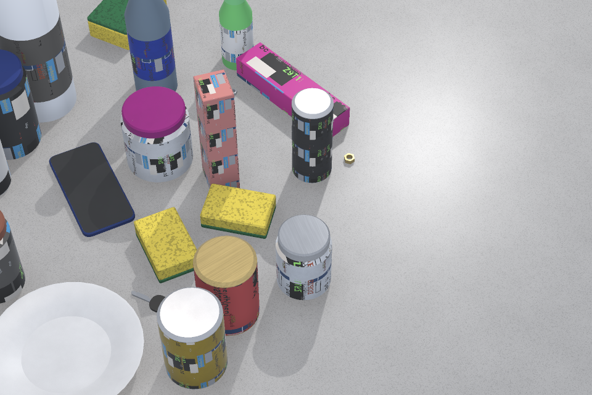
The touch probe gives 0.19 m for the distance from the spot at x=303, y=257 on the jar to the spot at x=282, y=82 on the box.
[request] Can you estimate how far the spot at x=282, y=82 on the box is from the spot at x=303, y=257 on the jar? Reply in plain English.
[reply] I get 0.19 m.
